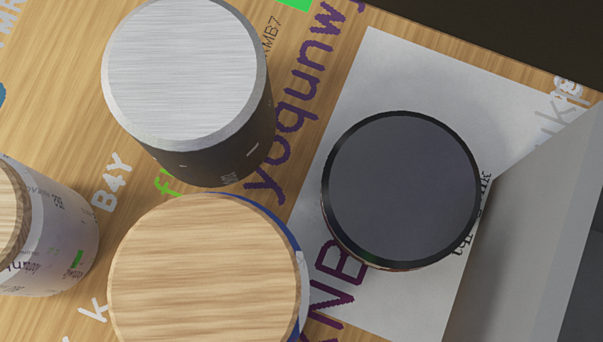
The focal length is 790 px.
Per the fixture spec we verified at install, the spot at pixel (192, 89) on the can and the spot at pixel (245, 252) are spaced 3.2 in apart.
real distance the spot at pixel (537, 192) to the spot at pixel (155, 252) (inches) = 6
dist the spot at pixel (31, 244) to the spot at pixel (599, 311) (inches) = 11.3
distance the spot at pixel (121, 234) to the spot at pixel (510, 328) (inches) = 8.9
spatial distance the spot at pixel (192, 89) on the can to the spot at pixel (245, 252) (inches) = 3.2
